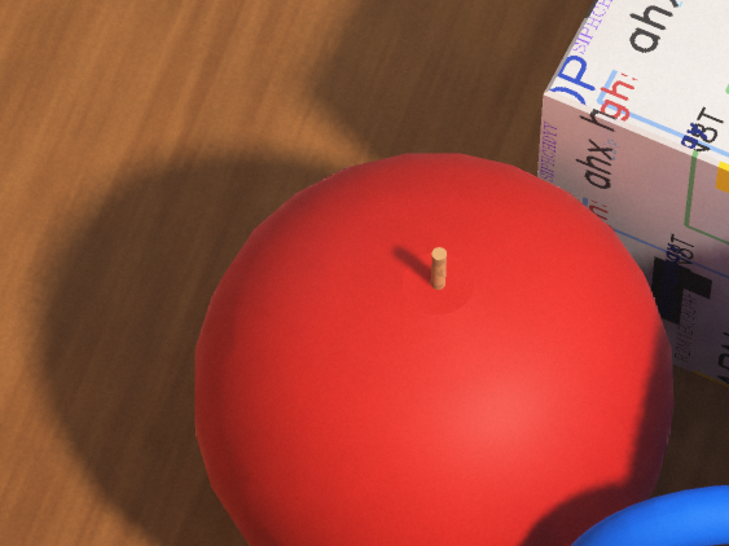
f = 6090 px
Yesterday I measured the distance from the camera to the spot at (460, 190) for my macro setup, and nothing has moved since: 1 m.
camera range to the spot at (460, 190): 1 m
